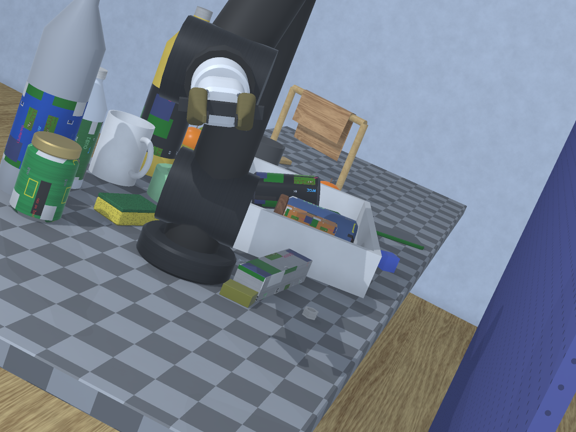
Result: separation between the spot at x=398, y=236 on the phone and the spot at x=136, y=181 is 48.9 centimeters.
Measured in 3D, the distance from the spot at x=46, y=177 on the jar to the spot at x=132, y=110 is 287.6 centimeters.
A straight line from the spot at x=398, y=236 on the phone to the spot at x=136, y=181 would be 48.9 centimeters long.
